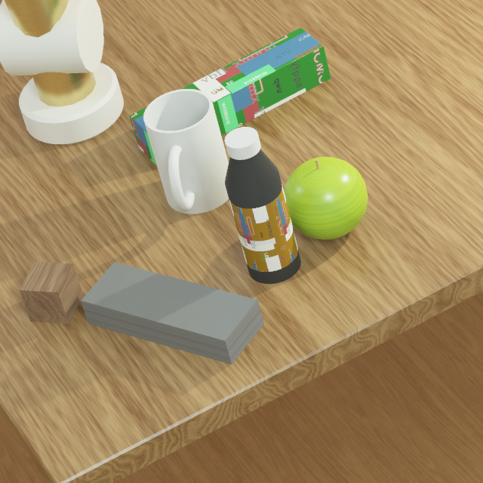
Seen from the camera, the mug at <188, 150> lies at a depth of 225 centimetres.
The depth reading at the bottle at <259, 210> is 214 centimetres.
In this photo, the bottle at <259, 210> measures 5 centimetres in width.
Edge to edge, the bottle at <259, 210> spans 5 centimetres.
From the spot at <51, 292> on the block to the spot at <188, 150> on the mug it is 20 centimetres.
